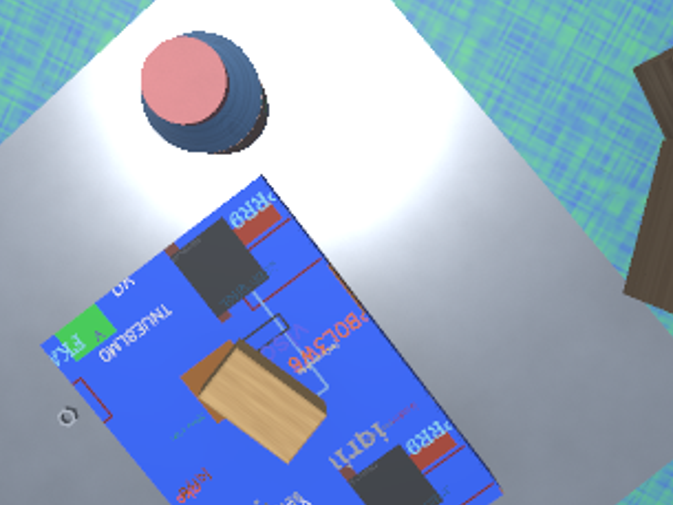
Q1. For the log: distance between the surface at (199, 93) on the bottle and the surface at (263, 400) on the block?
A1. 17.2 cm

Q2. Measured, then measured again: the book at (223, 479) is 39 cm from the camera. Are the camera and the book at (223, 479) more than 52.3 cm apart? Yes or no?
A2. No

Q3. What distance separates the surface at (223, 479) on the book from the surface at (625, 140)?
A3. 28.7 cm

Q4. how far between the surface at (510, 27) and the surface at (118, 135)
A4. 22.2 cm

